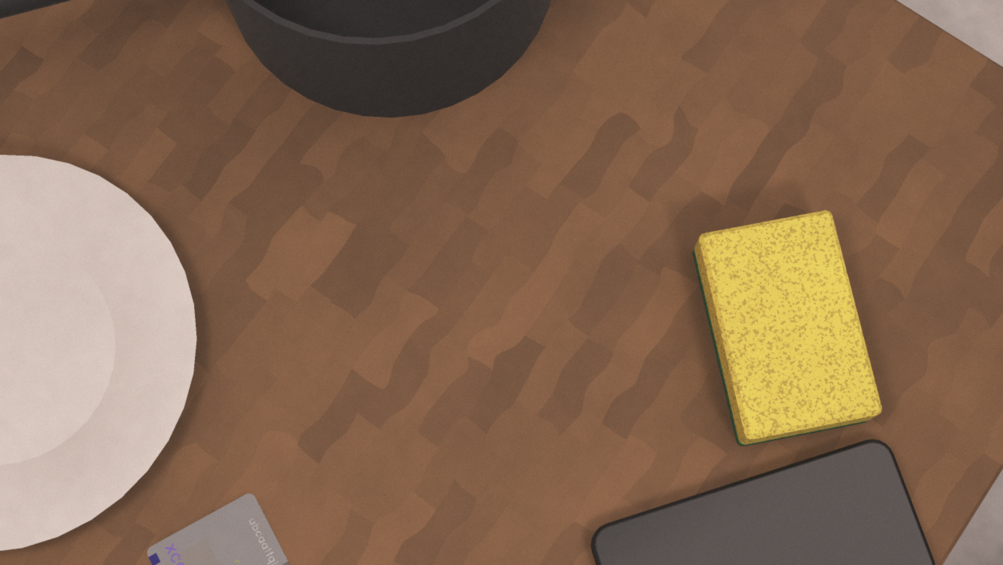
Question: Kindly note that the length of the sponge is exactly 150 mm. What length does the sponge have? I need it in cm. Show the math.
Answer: Actual span = 15.0 cm (from the question)
So the length is 15.0 cm.
